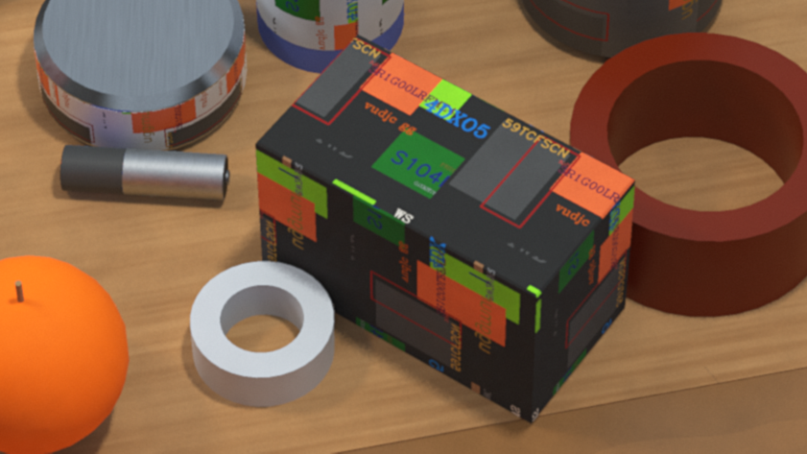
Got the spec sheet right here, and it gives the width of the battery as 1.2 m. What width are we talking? That 1.2 m doesn't fit this picture. I'd estimate 0.02 m.
